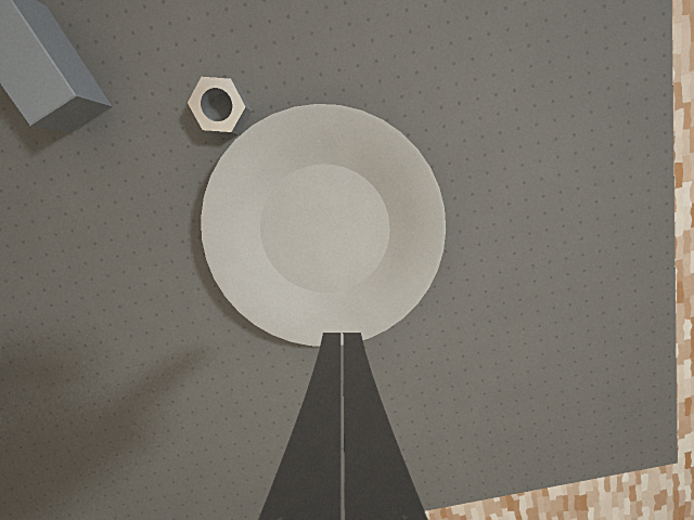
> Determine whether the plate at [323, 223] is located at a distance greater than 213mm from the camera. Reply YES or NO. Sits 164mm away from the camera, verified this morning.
NO
